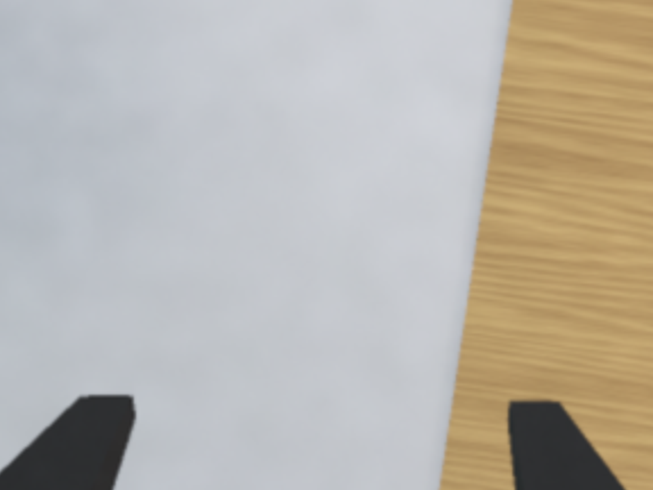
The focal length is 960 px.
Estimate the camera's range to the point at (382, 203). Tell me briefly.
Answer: Approximately 10 inches.
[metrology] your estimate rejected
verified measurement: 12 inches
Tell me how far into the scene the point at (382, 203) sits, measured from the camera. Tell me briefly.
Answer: Using the given value, 12 inches.
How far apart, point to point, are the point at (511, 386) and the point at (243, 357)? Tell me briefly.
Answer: I get 4 inches.
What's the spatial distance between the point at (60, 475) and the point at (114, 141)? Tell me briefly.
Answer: I get 7 inches.
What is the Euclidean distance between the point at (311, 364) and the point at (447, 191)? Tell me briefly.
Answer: Straight line: 3 inches.
